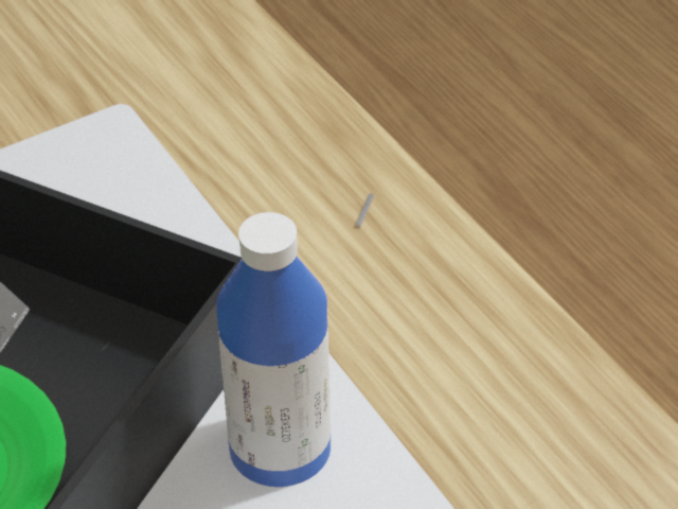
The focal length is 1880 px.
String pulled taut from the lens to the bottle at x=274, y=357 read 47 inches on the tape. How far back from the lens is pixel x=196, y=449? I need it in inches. 51.7 inches
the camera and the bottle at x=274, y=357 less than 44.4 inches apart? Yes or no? no
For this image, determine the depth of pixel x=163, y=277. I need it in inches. 53.8 inches
